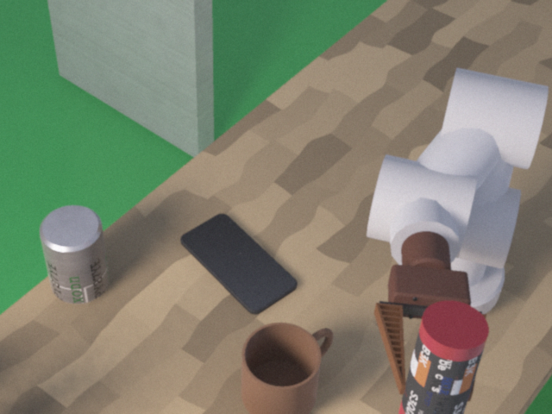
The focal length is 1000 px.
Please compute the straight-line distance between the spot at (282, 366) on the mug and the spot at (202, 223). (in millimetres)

Approx. 244 millimeters.

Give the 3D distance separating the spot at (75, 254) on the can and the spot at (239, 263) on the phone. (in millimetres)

Approx. 223 millimeters.

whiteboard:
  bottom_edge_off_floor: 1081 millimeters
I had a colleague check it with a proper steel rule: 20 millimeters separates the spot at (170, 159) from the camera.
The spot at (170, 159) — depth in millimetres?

Roughly 2423 millimeters. The 20 millimeters figure must have the wrong number or unit.

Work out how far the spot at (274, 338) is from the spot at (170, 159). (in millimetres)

Approx. 1312 millimeters.

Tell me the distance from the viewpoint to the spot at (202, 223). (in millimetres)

Approx. 1336 millimeters.

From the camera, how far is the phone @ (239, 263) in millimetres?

Approx. 1292 millimeters.

